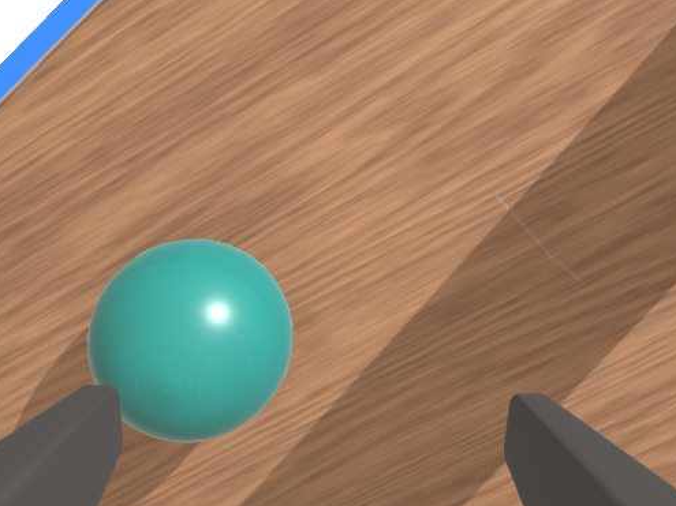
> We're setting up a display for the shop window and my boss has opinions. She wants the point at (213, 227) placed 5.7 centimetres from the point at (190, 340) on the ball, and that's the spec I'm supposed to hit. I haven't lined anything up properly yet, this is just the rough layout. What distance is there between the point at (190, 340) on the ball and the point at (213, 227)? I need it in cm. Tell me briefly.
Somewhere around 6.6 centimetres.
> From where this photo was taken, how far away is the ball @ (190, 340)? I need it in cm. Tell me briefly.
14.6 centimetres or so.
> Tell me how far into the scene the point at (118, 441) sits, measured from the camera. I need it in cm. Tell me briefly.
Roughly 9.9 centimetres from the viewpoint.
